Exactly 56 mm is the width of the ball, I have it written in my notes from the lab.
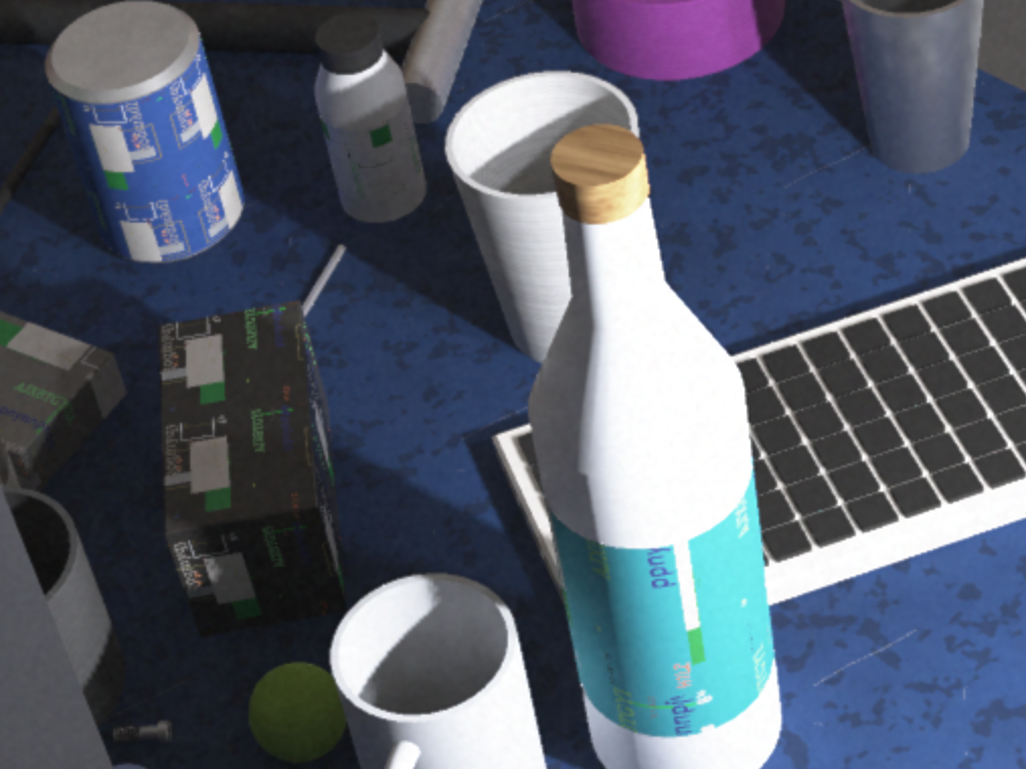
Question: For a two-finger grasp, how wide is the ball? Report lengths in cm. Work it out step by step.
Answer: Actual size = 5.6 cm (given)
No estimate is needed, so the answer is 5.6 cm.
